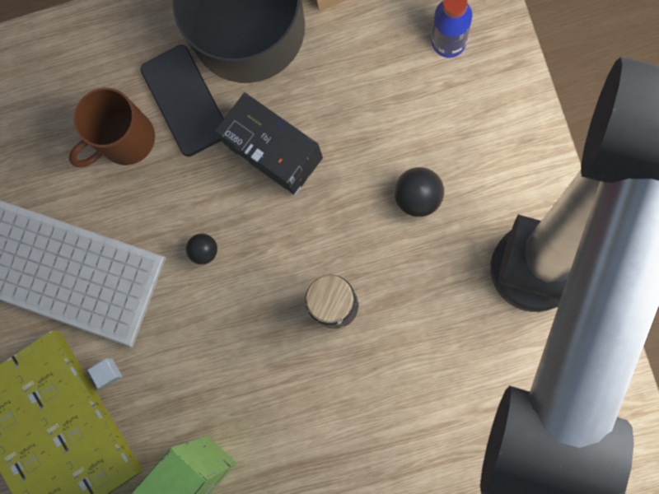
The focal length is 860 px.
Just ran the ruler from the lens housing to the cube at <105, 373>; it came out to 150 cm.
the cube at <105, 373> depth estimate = 150 cm.
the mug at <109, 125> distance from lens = 159.9 cm.
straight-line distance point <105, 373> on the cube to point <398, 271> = 54.2 cm.
